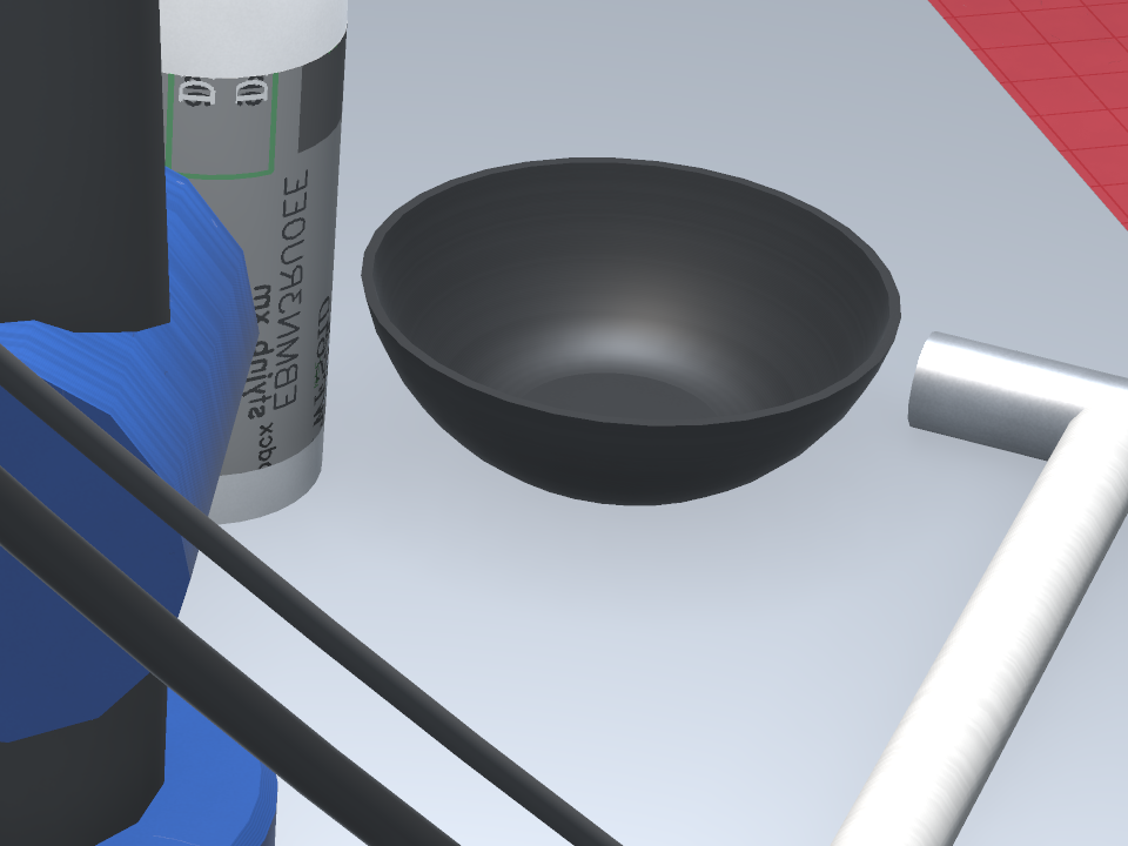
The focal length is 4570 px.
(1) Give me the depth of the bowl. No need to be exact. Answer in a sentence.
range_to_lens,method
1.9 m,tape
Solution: It's 1.9 m away.
